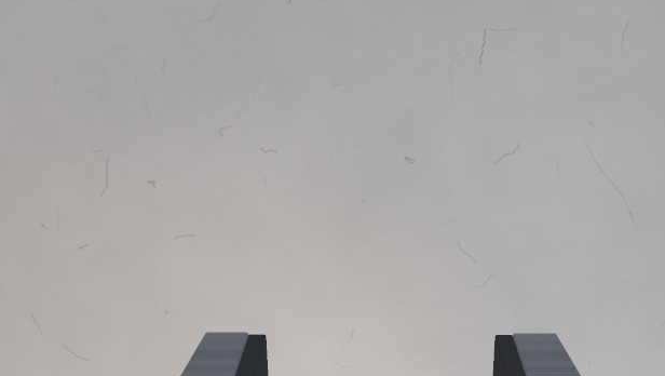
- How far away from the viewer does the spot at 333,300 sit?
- About 22.8 cm
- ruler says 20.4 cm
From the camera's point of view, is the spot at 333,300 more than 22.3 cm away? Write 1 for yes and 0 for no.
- 0
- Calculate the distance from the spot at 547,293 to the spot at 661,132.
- About 5 cm
